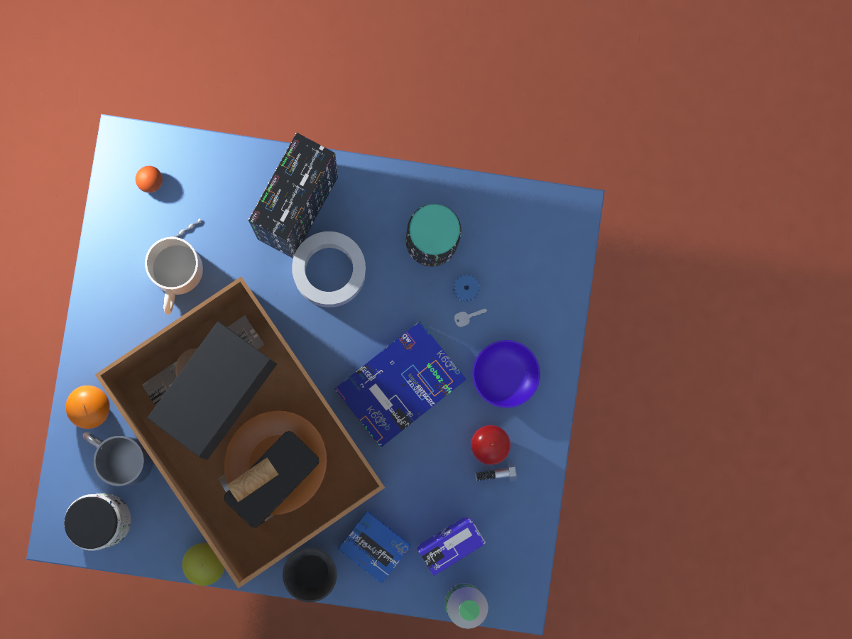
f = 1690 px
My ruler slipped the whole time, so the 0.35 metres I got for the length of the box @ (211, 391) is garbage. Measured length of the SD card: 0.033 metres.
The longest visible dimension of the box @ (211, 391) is 0.18 metres.
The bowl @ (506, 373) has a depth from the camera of 2.68 metres.
